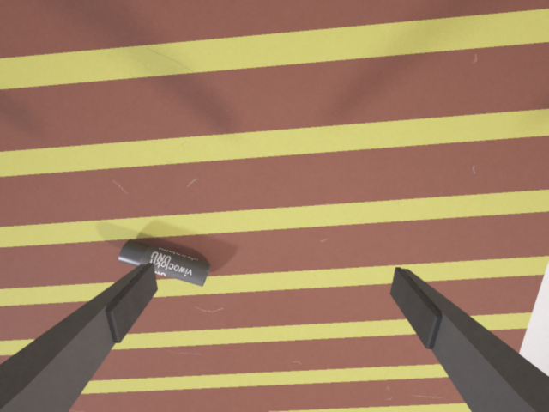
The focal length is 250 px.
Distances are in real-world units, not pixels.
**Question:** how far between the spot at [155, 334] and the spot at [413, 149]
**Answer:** 0.21 m.

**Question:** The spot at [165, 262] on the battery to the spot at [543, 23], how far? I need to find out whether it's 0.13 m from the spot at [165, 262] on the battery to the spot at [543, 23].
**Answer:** 0.22 m.

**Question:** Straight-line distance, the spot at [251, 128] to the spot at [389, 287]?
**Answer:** 0.13 m.

